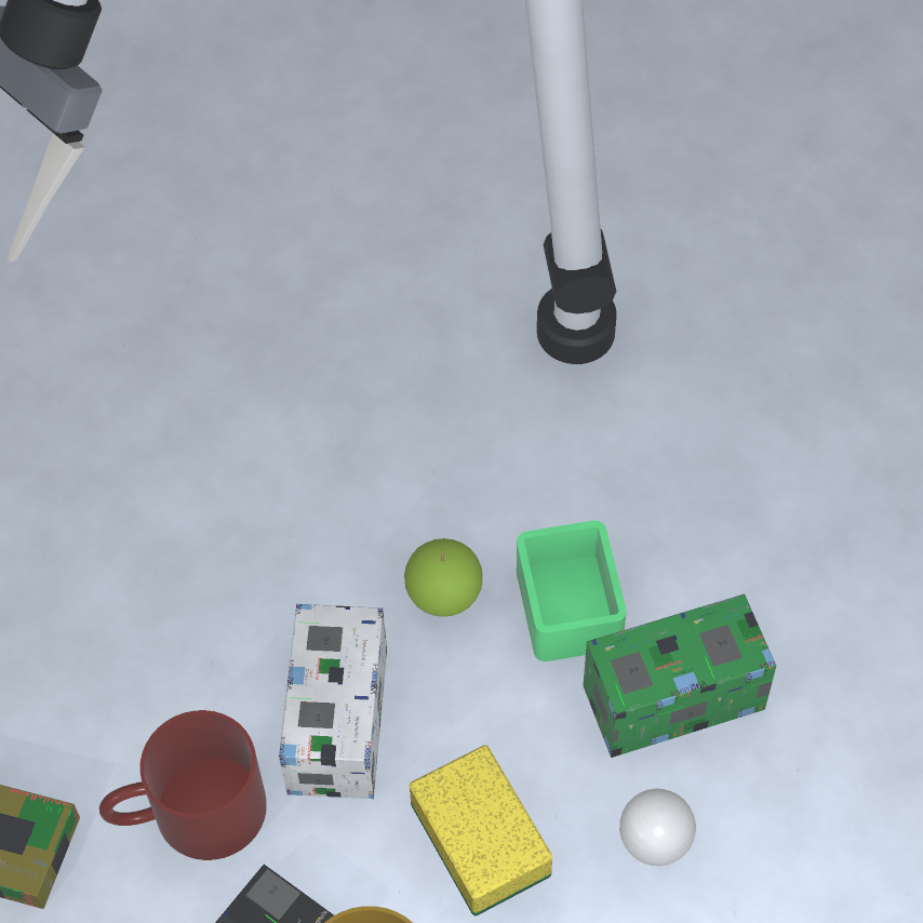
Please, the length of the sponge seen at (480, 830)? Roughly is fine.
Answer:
0.1 m.
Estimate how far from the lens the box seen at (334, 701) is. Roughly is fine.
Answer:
1.6 m.
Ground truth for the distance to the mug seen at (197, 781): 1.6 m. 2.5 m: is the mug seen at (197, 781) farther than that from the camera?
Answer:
No.
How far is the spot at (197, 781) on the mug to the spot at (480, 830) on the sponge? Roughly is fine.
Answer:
0.2 m.
